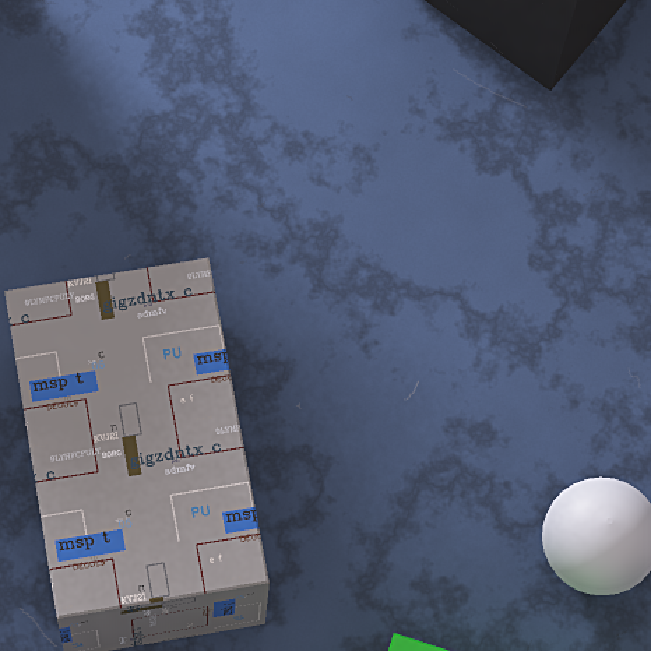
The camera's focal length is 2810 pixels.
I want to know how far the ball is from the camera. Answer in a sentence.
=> The range from the camera to the ball is 99.9 cm.
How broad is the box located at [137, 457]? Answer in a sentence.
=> Edge to edge, the box located at [137, 457] spans 7.4 cm.
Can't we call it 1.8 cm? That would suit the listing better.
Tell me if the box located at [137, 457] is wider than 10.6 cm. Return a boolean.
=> False
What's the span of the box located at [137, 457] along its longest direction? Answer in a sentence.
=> The overall length of the box located at [137, 457] works out to 13.4 cm.
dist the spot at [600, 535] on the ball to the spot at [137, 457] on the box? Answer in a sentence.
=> Measured in 3D, the distance from the spot at [600, 535] on the ball to the spot at [137, 457] on the box is 16.7 cm.
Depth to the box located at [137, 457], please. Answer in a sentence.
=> The distance from the camera to the box located at [137, 457] is 98.4 cm.
